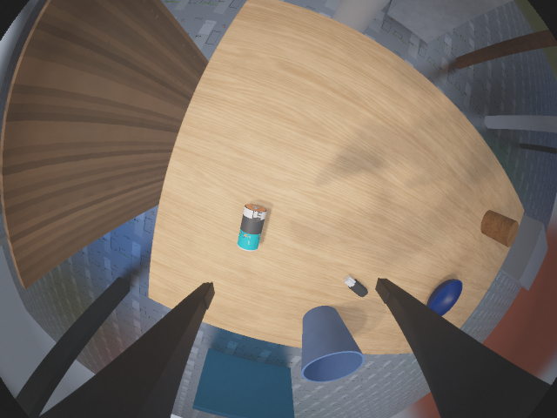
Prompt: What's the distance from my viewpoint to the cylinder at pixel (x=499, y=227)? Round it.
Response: About 21 centimetres from the camera.

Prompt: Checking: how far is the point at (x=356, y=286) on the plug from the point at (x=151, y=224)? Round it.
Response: approx 105 centimetres

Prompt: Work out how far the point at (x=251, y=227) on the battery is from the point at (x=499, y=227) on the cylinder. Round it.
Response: approx 45 centimetres

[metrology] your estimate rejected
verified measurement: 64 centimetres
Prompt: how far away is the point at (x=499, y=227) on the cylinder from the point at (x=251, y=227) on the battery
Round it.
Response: 64 centimetres

